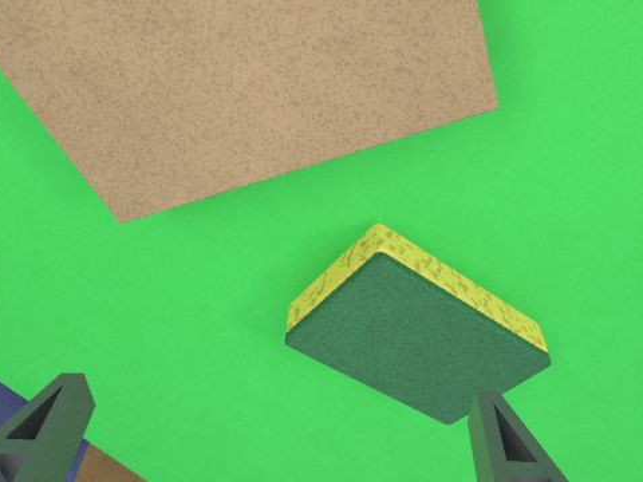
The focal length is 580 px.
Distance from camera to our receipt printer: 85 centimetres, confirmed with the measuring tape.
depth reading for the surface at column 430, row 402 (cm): 27.7
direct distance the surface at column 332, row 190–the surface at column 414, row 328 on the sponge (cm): 6.8
